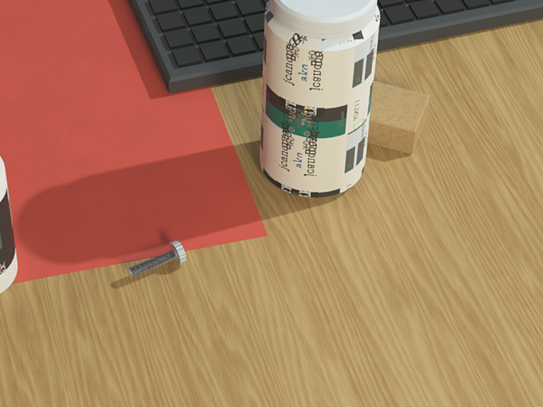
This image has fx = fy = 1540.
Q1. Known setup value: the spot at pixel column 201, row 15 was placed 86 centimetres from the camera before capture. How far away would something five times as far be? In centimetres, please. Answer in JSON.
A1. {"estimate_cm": 430}

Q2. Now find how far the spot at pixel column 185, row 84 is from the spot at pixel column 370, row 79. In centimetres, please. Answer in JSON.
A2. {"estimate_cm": 13.1}

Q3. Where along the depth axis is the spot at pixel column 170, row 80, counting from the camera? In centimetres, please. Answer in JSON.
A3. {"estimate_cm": 82.6}

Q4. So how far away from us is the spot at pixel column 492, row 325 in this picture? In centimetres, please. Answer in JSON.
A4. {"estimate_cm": 72.8}

